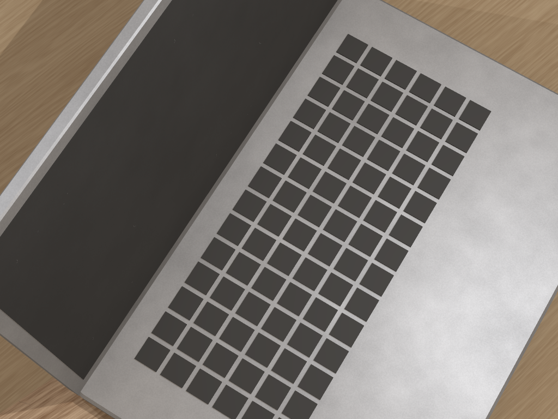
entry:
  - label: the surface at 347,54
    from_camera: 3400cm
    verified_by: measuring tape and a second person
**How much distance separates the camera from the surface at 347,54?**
Roughly 72.1cm. The 3400cm figure must have the wrong number or unit.

